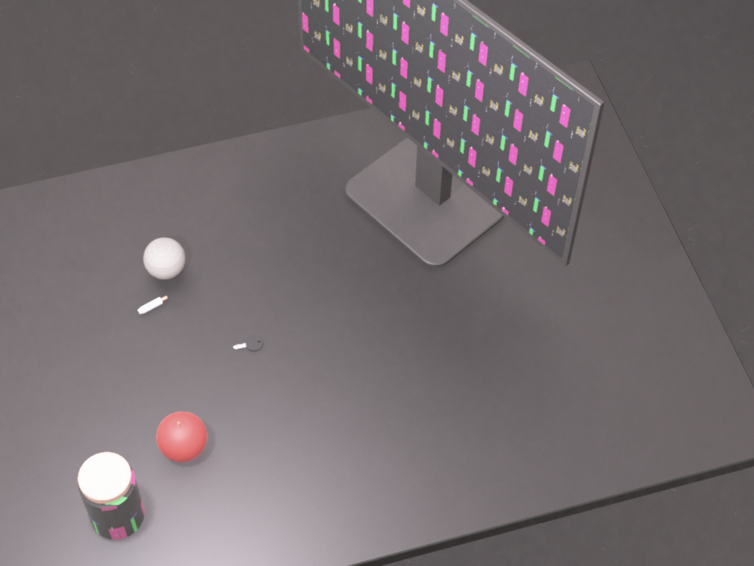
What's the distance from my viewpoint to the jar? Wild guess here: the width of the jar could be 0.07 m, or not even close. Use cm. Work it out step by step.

Actual size ≈ 7.2 cm
Endpoints: (84, 504), (137, 487)
Size in pixels = √((137 - 84)² + (504 - 487)²) = 56 px
Focal length ≈ 1420 px
Distance from the camera = focal length · actual size / size in pixels = 1420 · 7.2 / 56 = 182.6 cm
